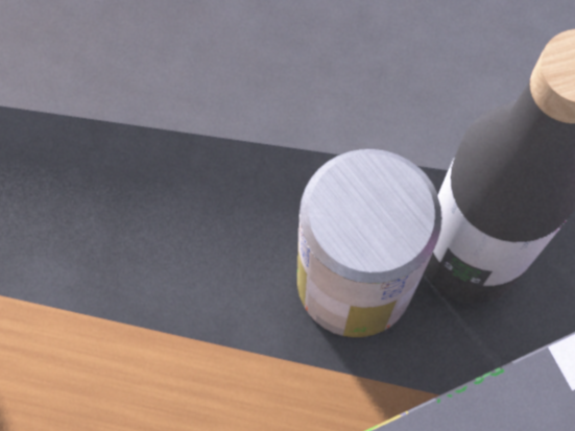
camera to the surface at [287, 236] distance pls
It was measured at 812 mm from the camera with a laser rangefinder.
812 mm.
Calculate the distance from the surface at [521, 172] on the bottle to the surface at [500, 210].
I get 37 mm.
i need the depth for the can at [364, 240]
The camera is 632 mm from the can at [364, 240].
